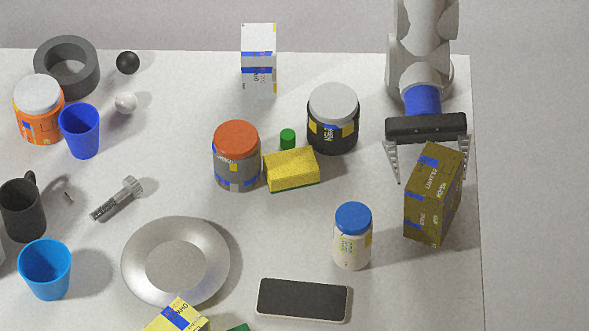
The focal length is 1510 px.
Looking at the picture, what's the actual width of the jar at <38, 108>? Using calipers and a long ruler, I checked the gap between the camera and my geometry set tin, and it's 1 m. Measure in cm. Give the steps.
Depth ≈ 255.0 cm
Opposite edges: (15, 115), (64, 103)
Apparent size = √((64 - 15)² + (115 - 103)²) = 50 px
Actual size = depth × apparent size / focal length = 255.0 × 50 / 1510 = 8.4 cm
